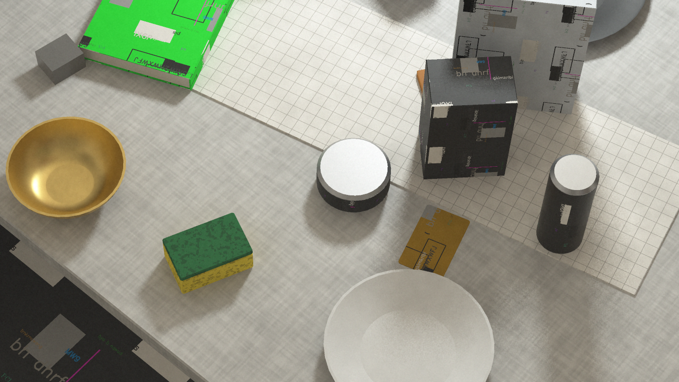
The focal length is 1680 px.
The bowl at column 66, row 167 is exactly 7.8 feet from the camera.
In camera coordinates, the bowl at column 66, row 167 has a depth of 7.8 feet.
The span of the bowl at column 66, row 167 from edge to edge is 0.5 feet.
